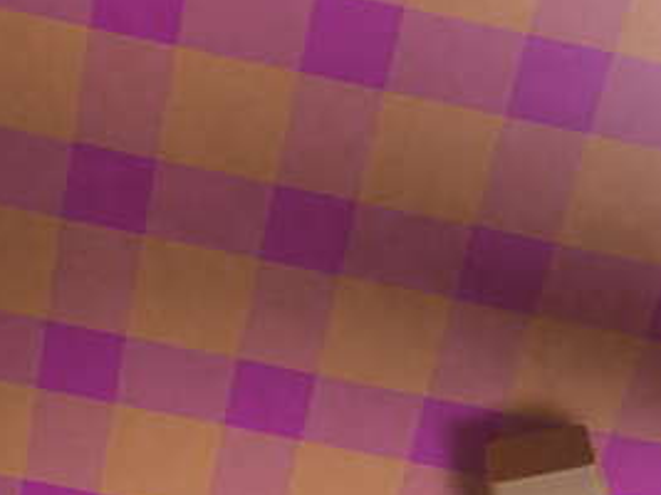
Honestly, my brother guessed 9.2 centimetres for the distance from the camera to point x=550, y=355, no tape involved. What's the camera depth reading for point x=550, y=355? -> Point x=550, y=355 sits about 11.1 centimetres away.
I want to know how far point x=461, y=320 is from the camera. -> Somewhere near 11 centimetres.
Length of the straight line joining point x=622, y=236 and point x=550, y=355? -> It's about 1.4 centimetres.
